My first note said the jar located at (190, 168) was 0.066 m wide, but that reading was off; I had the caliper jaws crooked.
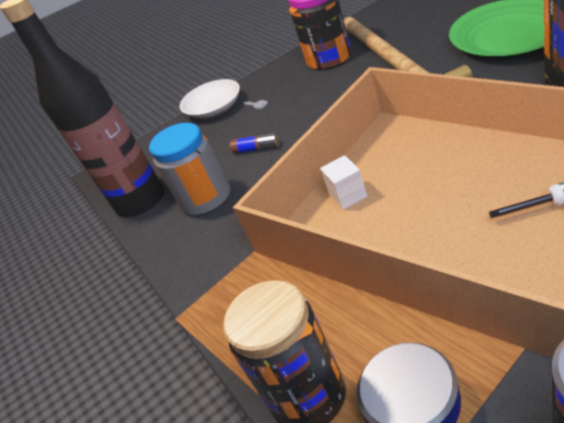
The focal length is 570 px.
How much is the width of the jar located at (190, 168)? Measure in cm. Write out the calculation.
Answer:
Depth ≈ 73.4 cm
Opposite edges: (164, 181), (215, 156)
Size in pixels = √((215 - 164)² + (181 - 156)²) = 57 px
True size = depth × size in pixels / focal length = 73.4 × 57 / 570 = 7.3 cm
